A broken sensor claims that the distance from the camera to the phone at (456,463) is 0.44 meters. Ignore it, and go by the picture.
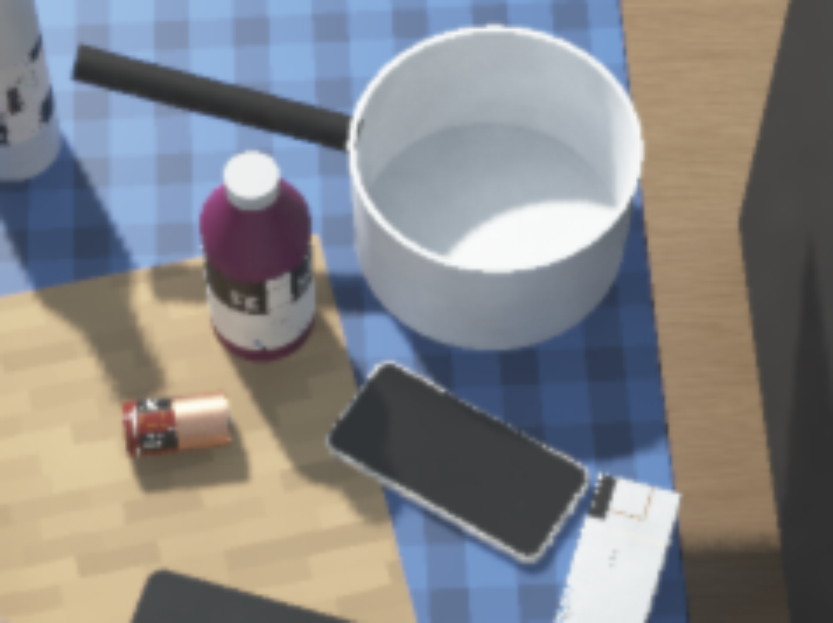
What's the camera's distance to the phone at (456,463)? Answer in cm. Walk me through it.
True size: about 6.7 cm
Edge pixels: (430, 508), (484, 413)
Size in the image = sqrt((484 - 430)^2 + (508 - 413)^2) = 109 px
Focal length: about 2550 px
Depth = focal length * true size / size in the image = 2550 * 6.7 / 109 = 156.7 cm
